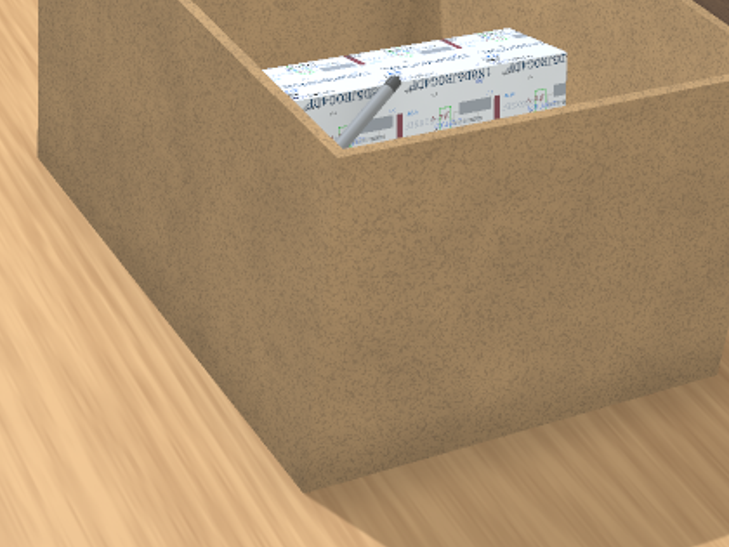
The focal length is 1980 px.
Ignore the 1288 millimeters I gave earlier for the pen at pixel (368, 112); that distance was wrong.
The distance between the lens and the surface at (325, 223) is 1030 millimeters.
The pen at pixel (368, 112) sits 1156 millimeters from the camera.
